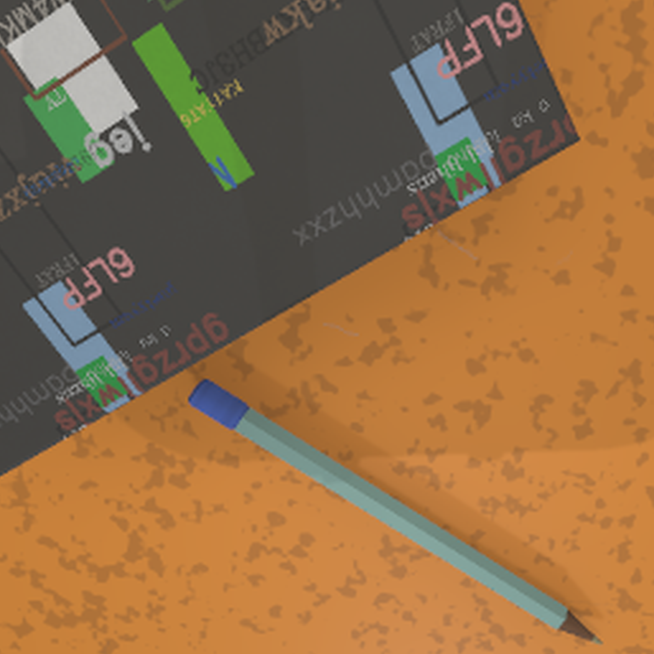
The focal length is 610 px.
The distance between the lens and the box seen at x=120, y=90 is 11 cm.
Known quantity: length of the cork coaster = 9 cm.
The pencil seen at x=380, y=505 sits 17 cm from the camera.
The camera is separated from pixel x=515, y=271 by 16 cm.
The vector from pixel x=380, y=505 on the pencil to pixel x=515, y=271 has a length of 8 cm.
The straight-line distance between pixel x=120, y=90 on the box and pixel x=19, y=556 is 16 cm.
